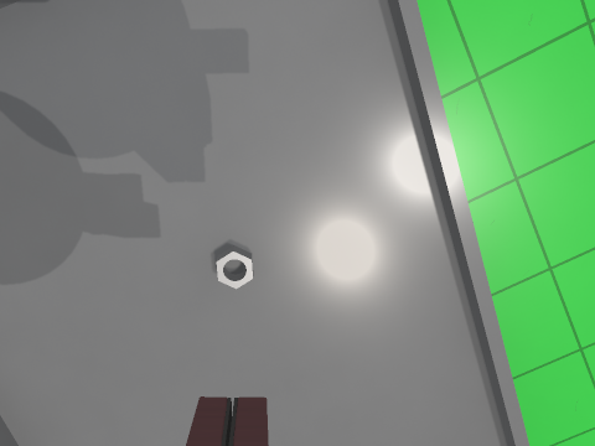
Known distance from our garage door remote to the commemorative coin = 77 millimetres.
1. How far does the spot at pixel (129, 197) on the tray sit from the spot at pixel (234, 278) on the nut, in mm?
60 millimetres.
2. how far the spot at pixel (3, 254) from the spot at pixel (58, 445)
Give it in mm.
107 millimetres.
